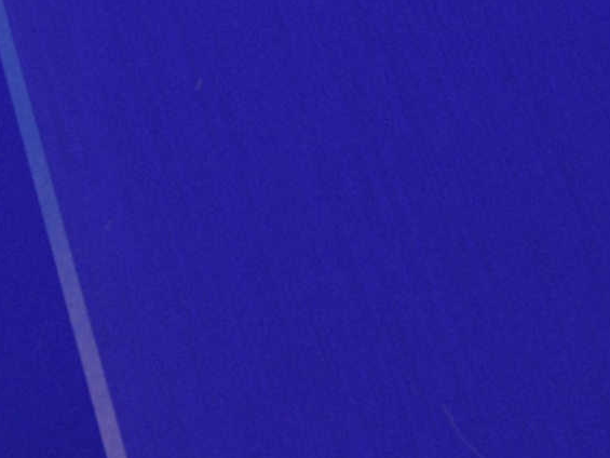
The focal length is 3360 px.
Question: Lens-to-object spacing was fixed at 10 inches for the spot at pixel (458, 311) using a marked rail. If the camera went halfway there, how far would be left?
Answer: Going by the figure you gave, it's 5 inches.

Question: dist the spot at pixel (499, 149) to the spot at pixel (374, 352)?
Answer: It comes to 1 inch.

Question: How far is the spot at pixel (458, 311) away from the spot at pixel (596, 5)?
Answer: It comes to 1.5 inches.

